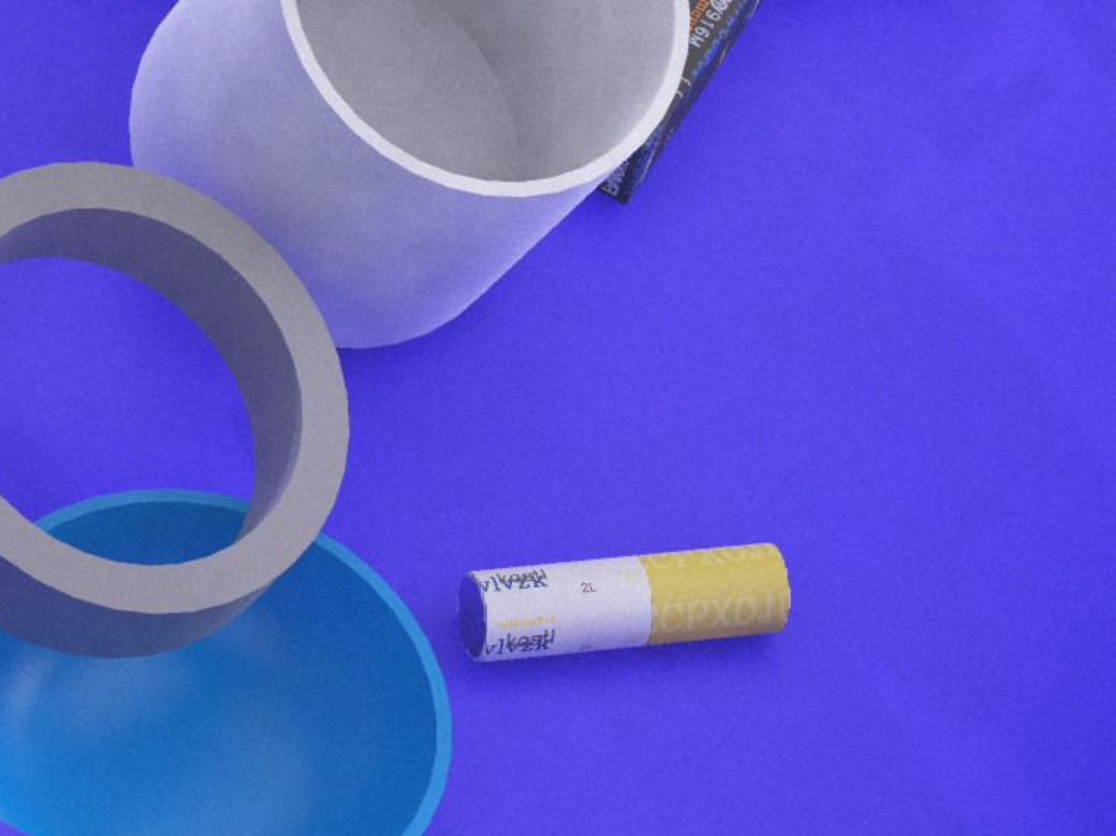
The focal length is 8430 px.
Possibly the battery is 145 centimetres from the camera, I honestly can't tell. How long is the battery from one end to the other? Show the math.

Distance from the camera ≈ 169.7 cm
Endpoints: (459, 618), (787, 585)
Span in the image = sqrt((787 - 459)^2 + (618 - 585)^2) = 330 px
Real span = distance from the camera * span in the image / focal length = 169.7 * 330 / 8430 = 6.6 cm
